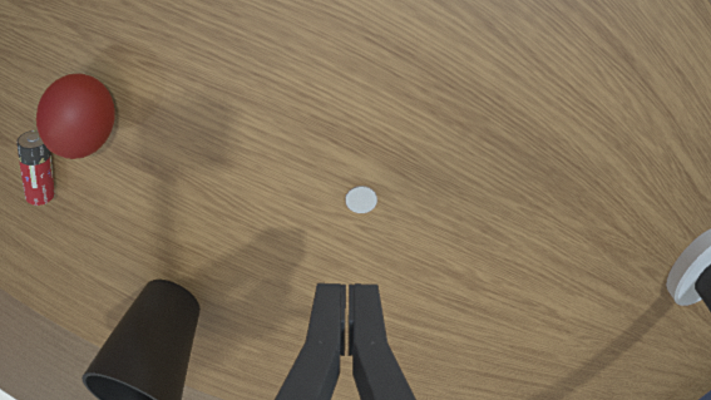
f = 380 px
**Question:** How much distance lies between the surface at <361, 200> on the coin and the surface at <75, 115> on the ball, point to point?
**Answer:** Approximately 6.8 inches.

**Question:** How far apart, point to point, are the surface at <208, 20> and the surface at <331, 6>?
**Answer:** Approximately 2.6 inches.

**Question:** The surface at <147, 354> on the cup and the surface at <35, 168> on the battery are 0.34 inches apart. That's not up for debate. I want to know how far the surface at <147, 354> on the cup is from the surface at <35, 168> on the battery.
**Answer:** 0.34 inches can't be right. It looks like about 5.9 inches.

